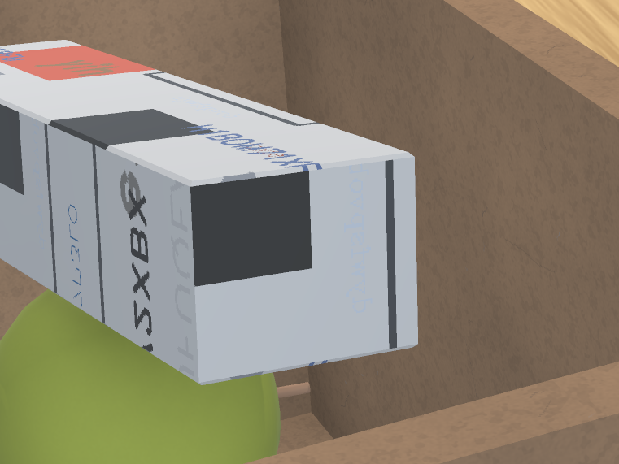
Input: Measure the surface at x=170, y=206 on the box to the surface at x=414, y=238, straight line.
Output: I'd say 4.7 cm.
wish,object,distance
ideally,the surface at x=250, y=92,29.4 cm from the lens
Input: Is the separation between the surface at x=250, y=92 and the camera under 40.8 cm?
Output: no
